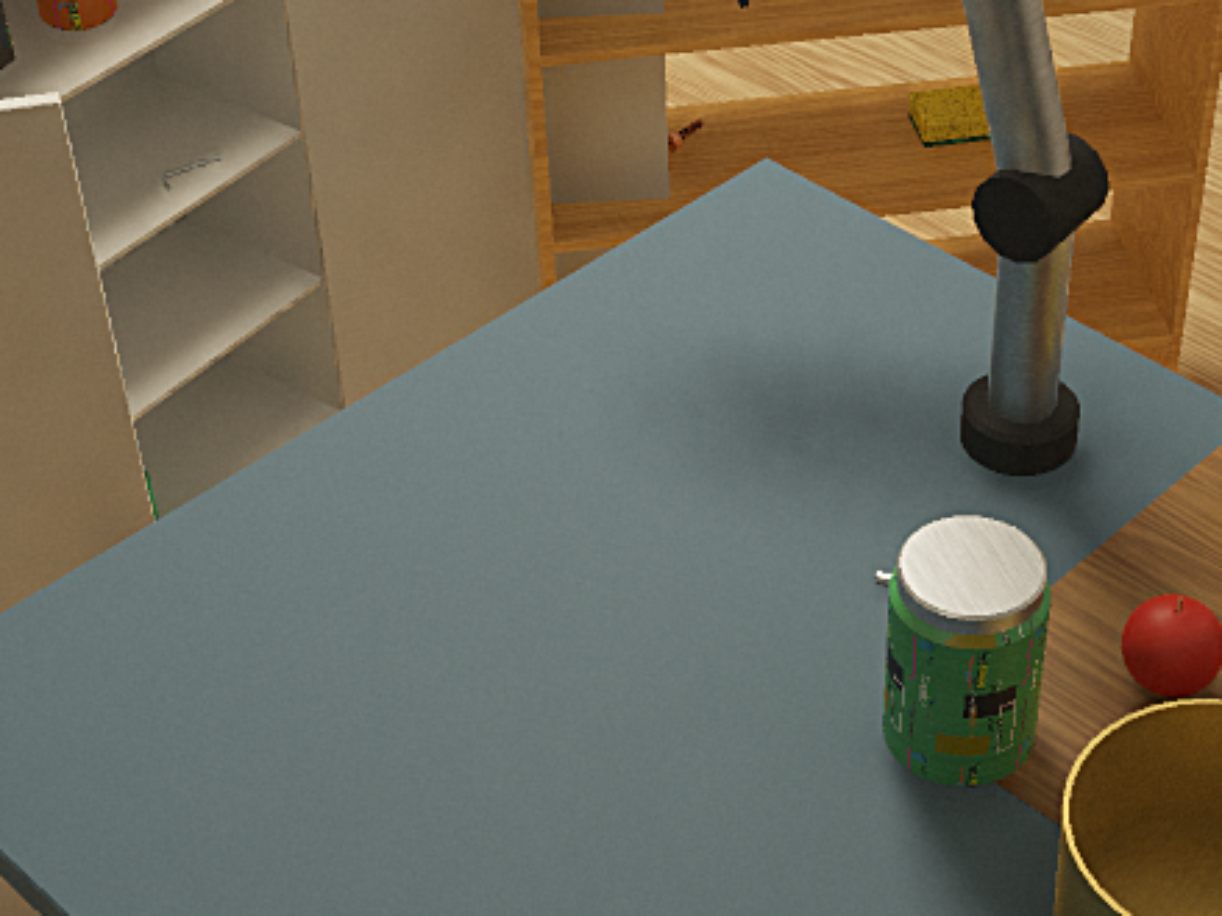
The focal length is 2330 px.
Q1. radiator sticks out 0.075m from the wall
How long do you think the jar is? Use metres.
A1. around 0.15m

